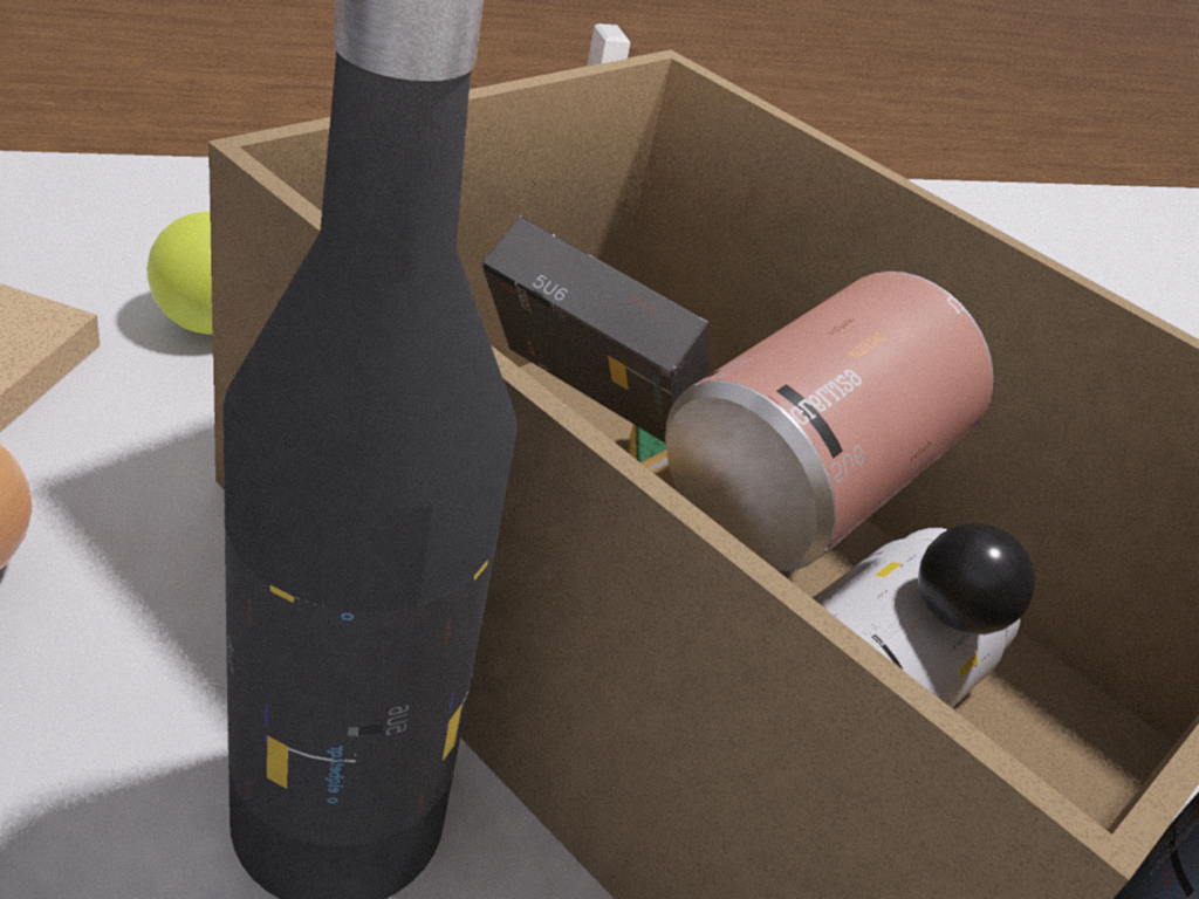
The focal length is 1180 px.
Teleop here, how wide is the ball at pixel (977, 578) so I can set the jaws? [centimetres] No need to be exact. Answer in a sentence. Width-wise, the ball at pixel (977, 578) comes in at 4 centimetres.
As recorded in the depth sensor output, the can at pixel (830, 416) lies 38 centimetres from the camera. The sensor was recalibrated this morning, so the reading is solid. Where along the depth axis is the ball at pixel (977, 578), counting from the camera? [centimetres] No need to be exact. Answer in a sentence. The ball at pixel (977, 578) sits 42 centimetres from the camera.
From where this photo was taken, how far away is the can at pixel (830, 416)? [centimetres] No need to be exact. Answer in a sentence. The range from the camera to the can at pixel (830, 416) is 38 centimetres.
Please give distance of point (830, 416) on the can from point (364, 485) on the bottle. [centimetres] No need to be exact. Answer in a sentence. In the real scene, point (830, 416) on the can and point (364, 485) on the bottle are separated by 17 centimetres, point to point.
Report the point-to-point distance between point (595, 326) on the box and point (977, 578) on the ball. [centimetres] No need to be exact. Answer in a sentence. The direct distance between point (595, 326) on the box and point (977, 578) on the ball works out to 17 centimetres.
